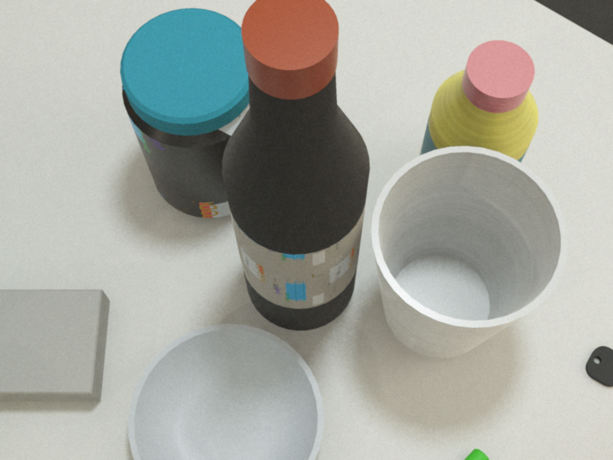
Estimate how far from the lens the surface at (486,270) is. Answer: approx. 46.8 cm
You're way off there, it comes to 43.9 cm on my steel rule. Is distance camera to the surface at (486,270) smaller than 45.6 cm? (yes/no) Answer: yes
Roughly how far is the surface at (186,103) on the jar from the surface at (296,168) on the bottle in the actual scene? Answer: approx. 9.6 cm
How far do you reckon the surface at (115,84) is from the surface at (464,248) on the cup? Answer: approx. 21.7 cm
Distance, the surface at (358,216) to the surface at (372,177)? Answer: approx. 13.5 cm
